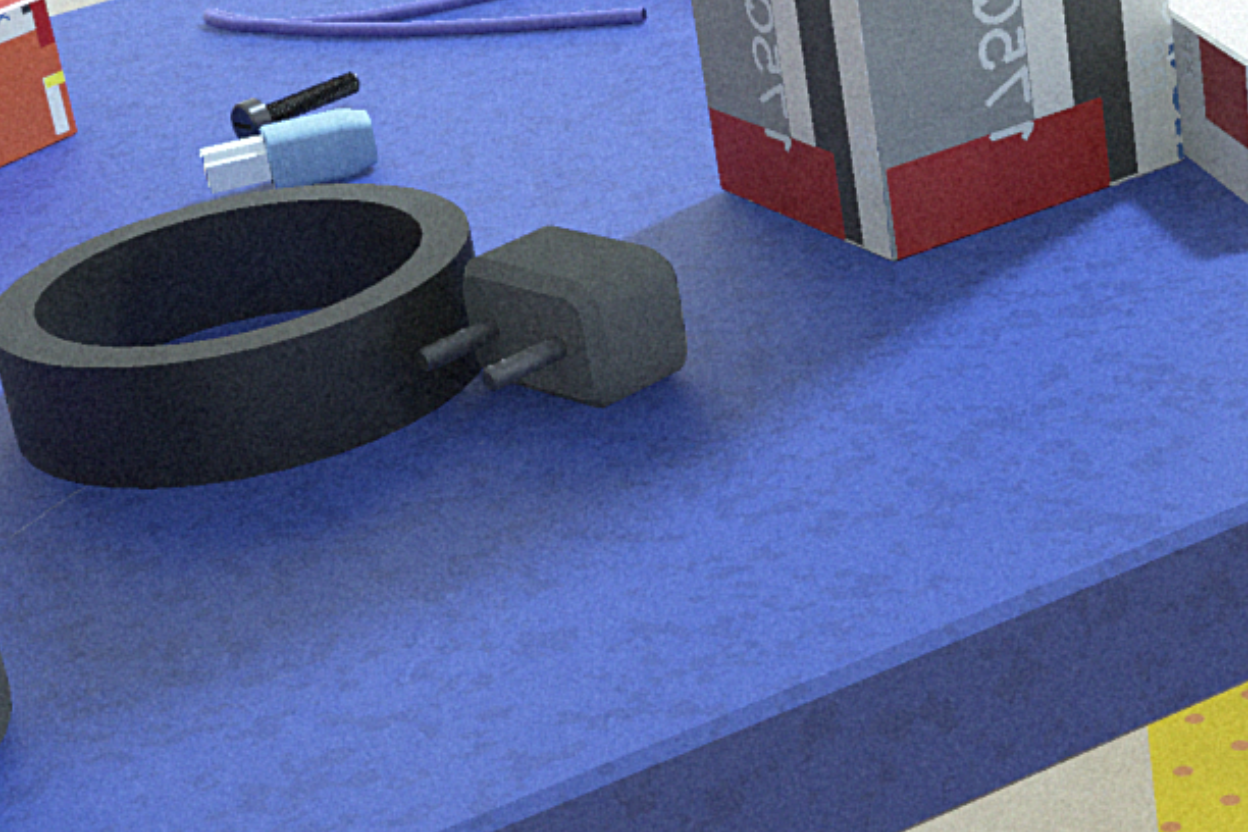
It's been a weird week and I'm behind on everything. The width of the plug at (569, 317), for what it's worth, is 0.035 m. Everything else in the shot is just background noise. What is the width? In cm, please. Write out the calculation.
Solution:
Actual size = 3.5 cm (as stated)
No estimate is needed, so the answer is 3.5 cm.
